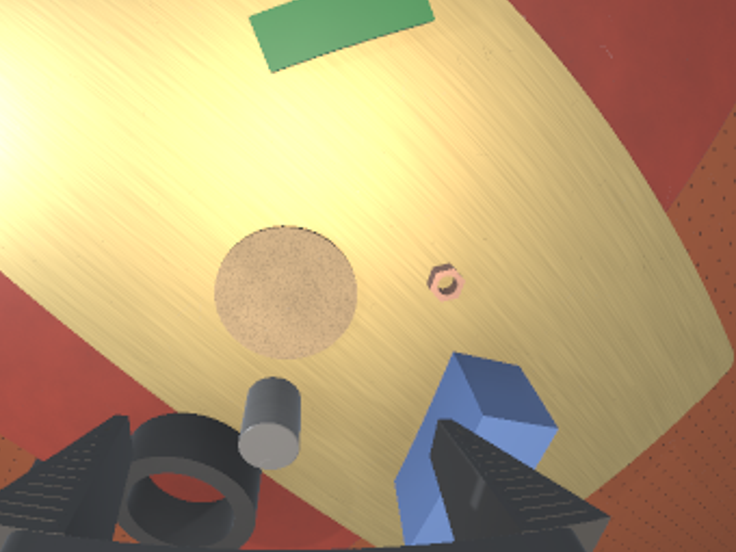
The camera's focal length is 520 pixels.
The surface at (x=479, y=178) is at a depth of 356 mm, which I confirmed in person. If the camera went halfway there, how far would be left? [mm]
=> 178 mm.
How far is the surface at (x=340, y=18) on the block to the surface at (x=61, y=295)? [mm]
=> 284 mm.
